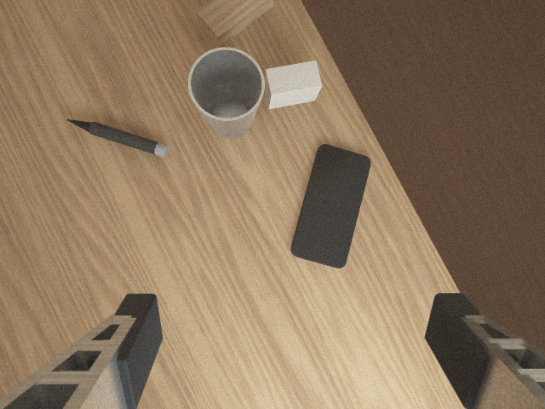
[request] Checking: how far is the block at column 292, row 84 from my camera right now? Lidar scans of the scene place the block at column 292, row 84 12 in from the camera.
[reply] That's given as 12 in.
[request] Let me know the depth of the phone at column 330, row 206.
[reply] 13 in.
